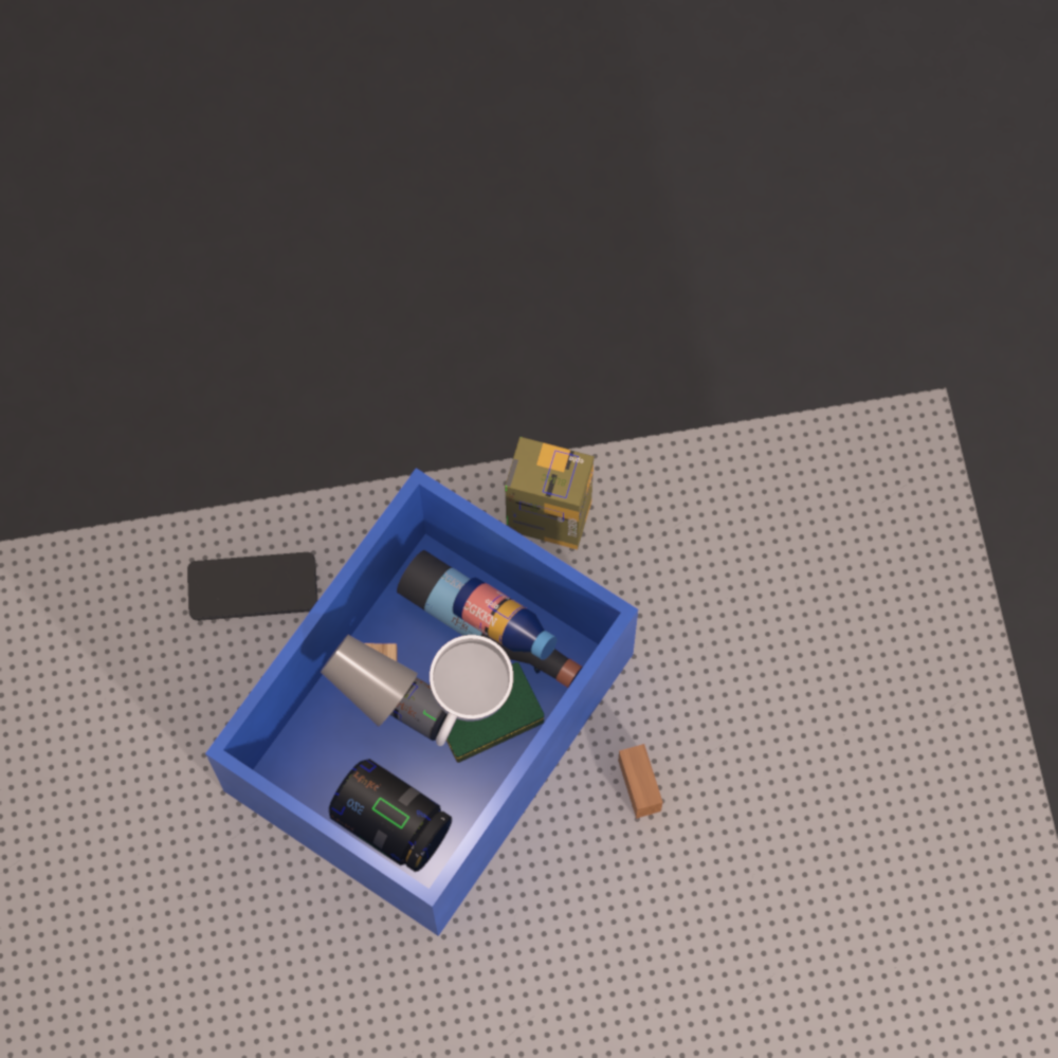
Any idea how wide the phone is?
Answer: 0.07 m
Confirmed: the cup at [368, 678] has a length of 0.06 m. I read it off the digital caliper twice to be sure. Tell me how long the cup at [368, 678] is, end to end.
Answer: 0.06 m
